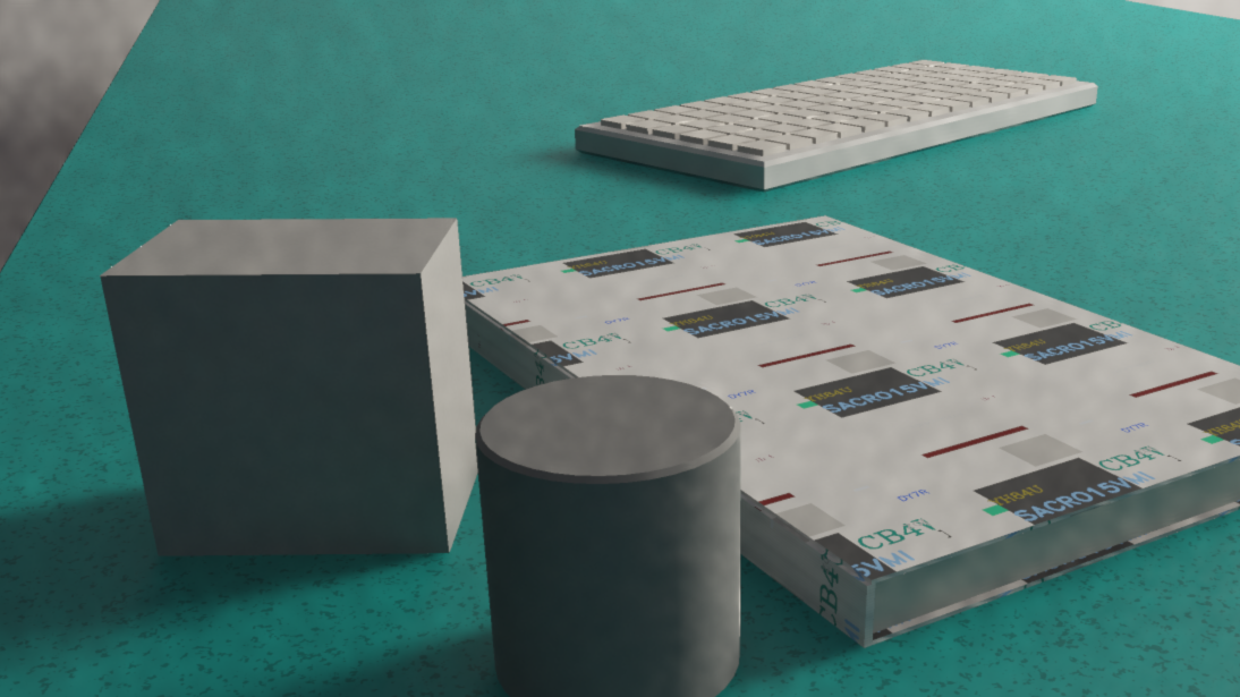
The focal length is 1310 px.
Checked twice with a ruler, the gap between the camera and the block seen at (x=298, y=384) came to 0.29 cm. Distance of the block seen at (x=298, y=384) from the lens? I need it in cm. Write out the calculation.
0.29 cm can't be right, so I'll go by the picture.
True size ≈ 7.4 cm
Edge pixels: (124, 388), (470, 385)
Size in the image = √((470 - 124)² + (388 - 385)²) = 346 px
Depth = focal length × true size / size in the image = 1310 × 7.4 / 346 = 28.0 cm
